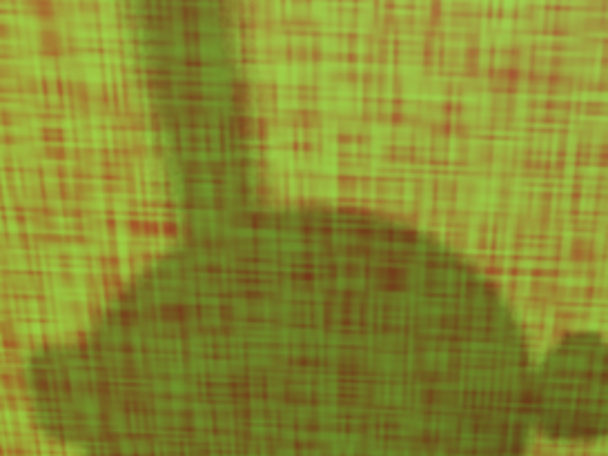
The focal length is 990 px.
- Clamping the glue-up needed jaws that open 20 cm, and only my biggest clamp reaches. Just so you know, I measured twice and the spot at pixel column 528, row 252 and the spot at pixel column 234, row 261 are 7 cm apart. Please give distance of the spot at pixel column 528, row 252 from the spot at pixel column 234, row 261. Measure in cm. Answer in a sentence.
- You said it's 7 cm.
